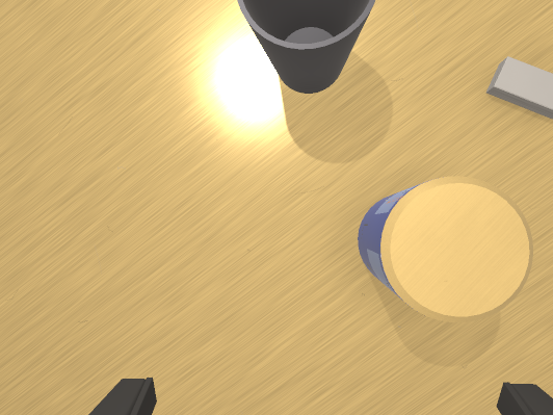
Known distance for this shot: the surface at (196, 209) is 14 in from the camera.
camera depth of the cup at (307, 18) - 13 in
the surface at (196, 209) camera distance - 14 in
